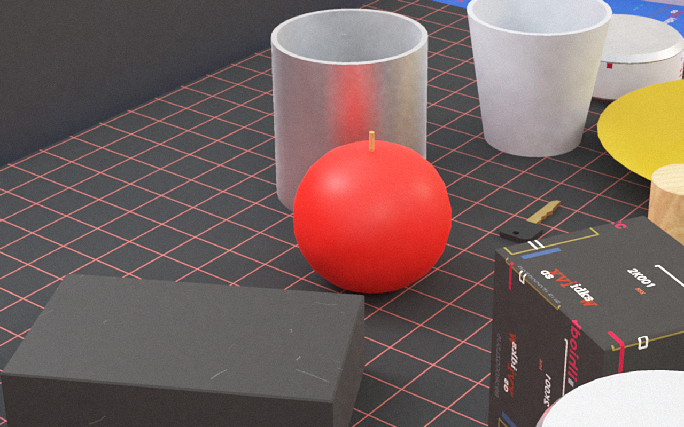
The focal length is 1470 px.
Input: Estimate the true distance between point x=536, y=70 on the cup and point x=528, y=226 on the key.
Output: Approx. 10.5cm
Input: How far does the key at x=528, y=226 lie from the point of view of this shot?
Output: Approx. 81.8cm
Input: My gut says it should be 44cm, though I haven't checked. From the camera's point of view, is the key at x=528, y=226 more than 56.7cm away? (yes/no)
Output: Yes
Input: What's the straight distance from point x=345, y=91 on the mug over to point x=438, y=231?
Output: Approx. 10.6cm
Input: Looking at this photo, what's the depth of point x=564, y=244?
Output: Approx. 55.7cm
